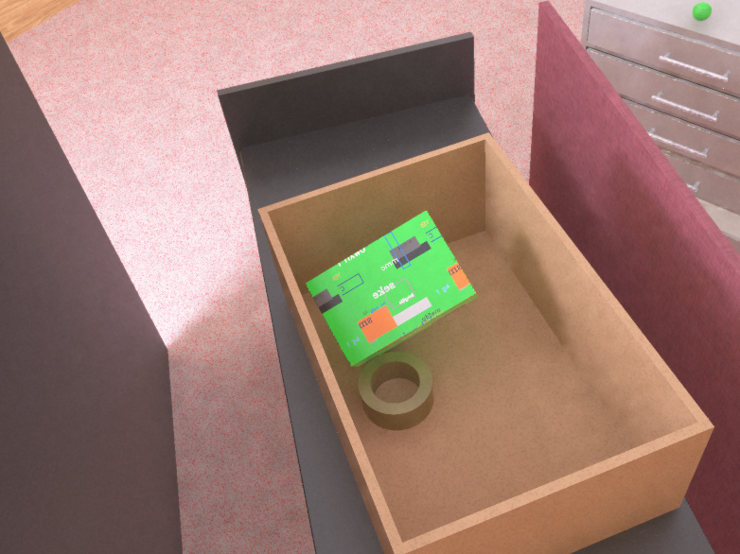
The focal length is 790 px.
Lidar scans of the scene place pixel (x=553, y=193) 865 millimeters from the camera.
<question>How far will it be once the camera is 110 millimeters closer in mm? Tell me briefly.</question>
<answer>That would be 755 millimeters.</answer>
